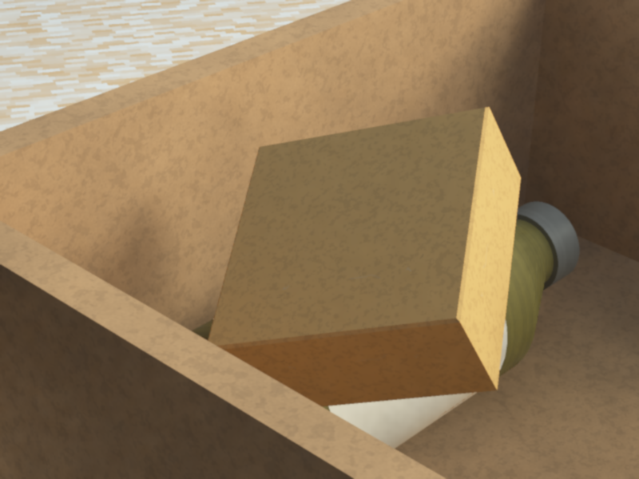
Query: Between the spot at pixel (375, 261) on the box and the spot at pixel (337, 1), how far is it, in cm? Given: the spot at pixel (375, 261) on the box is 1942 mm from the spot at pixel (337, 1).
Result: 194.2 cm
